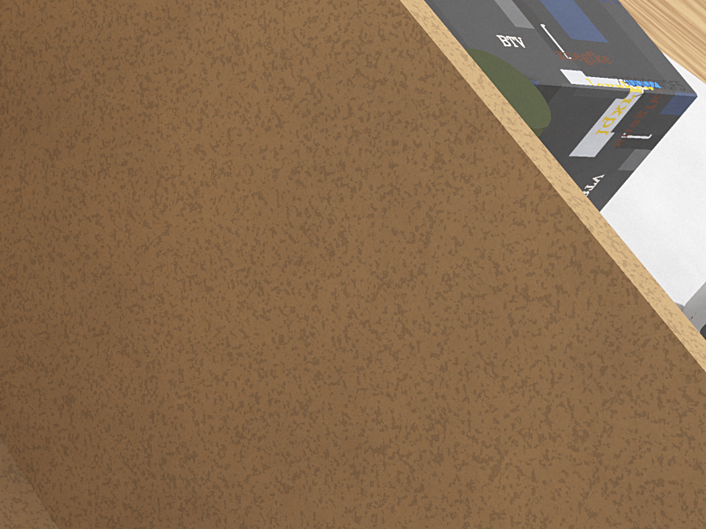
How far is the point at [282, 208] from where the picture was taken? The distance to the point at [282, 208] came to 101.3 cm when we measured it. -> 101.3 cm, going by the figure you gave.
